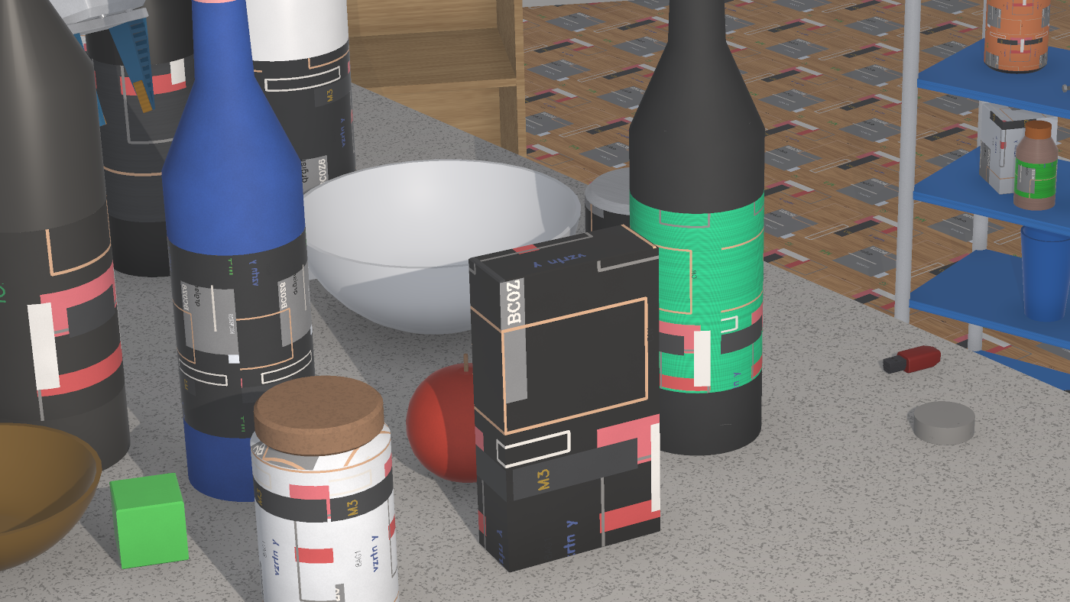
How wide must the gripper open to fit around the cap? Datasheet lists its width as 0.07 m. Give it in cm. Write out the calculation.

True size ≈ 7.0 cm (given)
There's nothing to calculate: the width is 7.0 cm.
